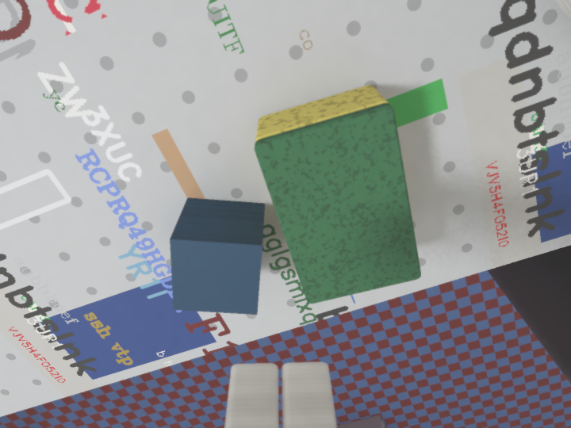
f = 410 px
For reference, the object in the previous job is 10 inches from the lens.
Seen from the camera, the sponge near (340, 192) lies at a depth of 6.9 inches.
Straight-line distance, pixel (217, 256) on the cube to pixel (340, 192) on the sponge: 2.5 inches.
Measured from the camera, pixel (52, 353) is 10.9 inches away.
